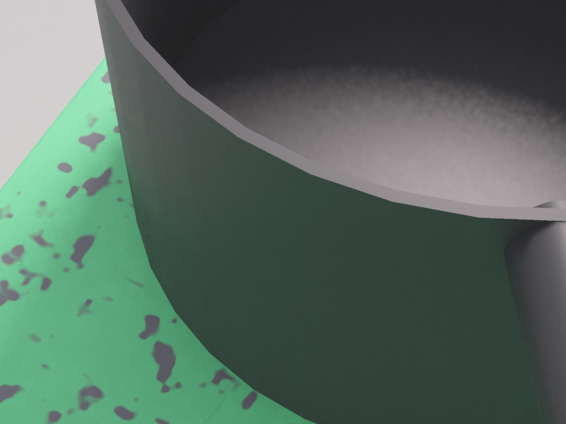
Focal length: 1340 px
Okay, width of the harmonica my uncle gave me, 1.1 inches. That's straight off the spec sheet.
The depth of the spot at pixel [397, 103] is 17 inches.
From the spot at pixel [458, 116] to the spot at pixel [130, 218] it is 4 inches.
